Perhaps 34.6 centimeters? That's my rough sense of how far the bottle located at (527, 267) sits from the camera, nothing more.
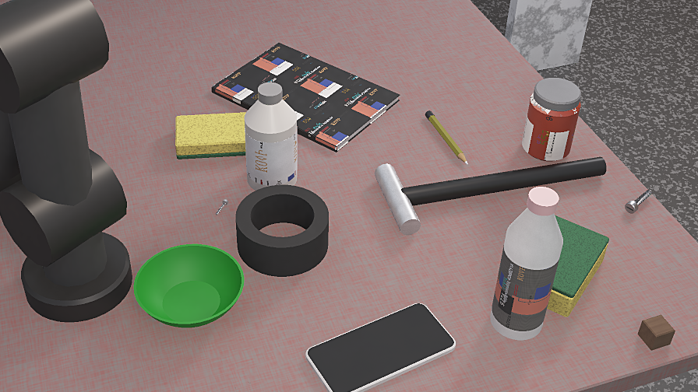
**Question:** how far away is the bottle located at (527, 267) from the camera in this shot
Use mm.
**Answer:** 977

